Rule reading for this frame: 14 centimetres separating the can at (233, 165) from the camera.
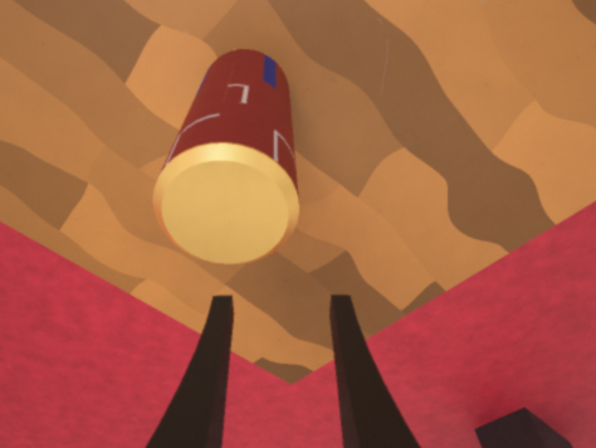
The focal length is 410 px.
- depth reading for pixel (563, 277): 140.2 centimetres
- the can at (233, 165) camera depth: 14 centimetres
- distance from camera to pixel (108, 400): 172.6 centimetres
